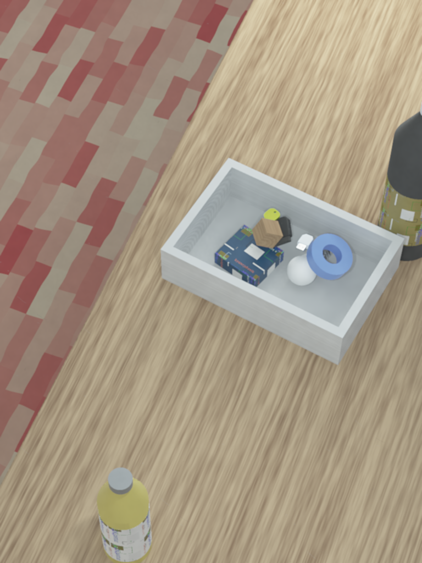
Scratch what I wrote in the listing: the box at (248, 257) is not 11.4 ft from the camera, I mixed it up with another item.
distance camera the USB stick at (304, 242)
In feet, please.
6.6
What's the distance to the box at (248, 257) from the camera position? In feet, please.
6.7
